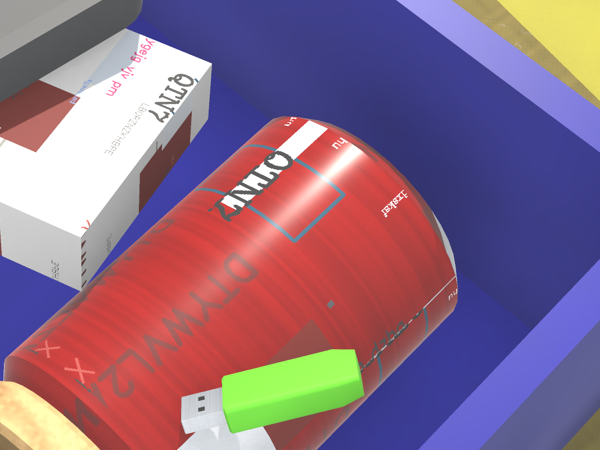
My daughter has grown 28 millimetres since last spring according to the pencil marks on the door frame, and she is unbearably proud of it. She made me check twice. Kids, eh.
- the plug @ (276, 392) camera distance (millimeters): 444
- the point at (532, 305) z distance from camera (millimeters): 549
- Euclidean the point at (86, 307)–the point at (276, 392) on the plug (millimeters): 69
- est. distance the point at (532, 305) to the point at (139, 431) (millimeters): 155
